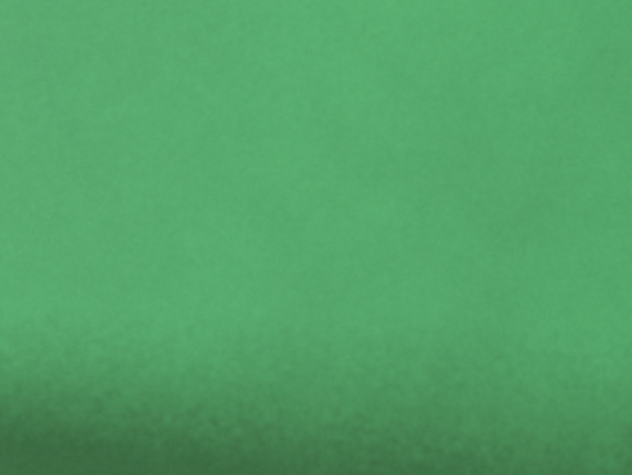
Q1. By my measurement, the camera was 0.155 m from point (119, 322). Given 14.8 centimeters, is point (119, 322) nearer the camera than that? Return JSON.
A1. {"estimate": false}

